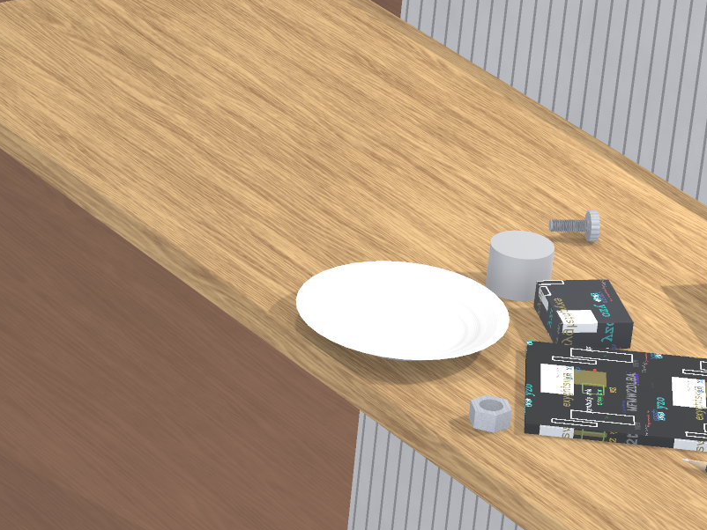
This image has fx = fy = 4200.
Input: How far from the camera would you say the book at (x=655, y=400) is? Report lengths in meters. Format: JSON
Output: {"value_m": 3.62}
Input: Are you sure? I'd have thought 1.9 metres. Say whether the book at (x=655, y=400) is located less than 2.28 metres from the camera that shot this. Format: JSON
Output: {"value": false}
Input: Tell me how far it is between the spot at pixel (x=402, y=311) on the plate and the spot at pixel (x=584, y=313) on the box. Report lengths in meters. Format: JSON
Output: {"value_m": 0.16}
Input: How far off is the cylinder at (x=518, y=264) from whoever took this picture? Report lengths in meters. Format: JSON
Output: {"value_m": 3.77}
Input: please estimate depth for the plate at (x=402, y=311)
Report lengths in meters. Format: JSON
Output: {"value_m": 3.74}
